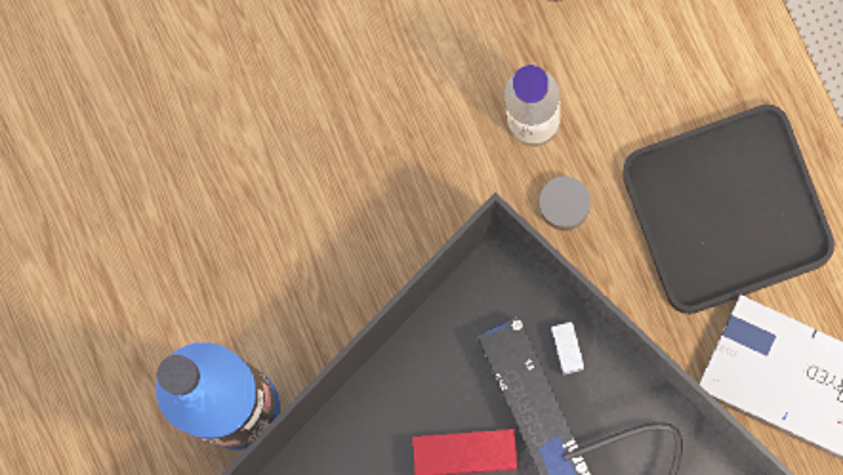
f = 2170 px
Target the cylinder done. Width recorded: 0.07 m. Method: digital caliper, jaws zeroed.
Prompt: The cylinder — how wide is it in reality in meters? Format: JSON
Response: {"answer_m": 0.07}

